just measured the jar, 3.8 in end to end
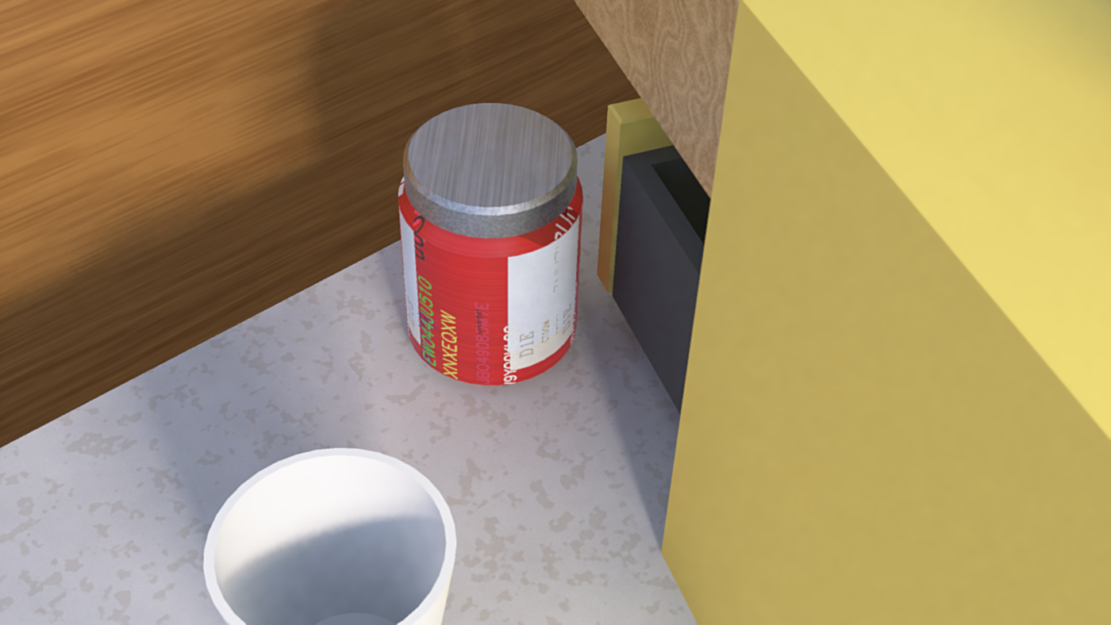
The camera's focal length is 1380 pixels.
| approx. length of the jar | 3.8 in |
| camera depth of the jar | 17.2 in |
